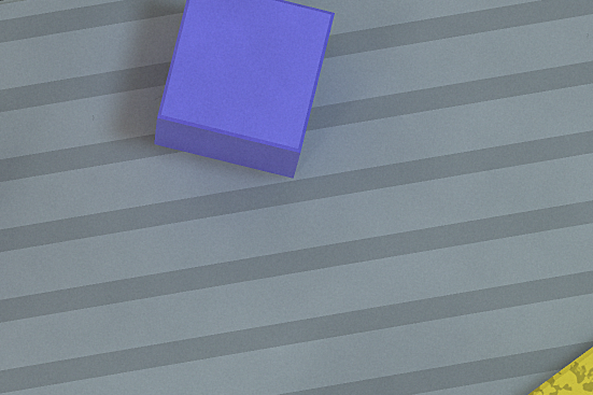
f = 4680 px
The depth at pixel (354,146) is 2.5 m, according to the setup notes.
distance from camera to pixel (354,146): 2.5 m
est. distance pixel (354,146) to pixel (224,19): 0.12 m
